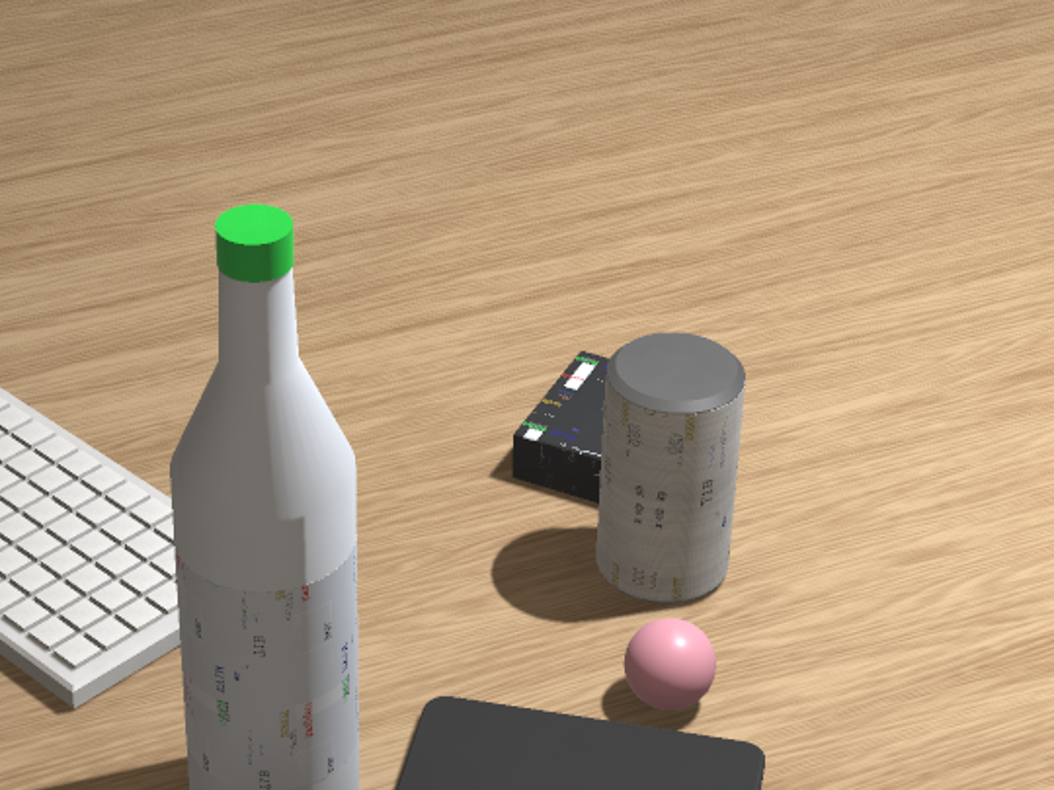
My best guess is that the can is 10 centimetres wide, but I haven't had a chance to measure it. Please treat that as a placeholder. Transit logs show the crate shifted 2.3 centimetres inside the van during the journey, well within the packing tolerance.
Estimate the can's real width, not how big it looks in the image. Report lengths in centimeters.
About 6 centimetres

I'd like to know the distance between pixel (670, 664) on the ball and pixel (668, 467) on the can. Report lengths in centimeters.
About 10 centimetres

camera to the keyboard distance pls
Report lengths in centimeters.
About 134 centimetres

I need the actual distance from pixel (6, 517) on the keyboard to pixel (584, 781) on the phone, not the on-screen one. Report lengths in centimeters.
About 34 centimetres

